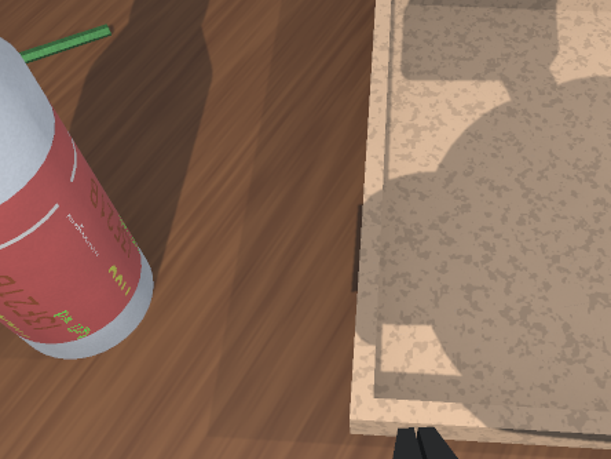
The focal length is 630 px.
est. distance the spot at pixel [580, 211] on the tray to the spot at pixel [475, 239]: 43 mm
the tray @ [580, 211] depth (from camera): 235 mm
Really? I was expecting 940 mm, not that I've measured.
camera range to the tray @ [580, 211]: 235 mm
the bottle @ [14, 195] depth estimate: 152 mm
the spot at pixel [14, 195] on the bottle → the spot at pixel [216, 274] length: 94 mm
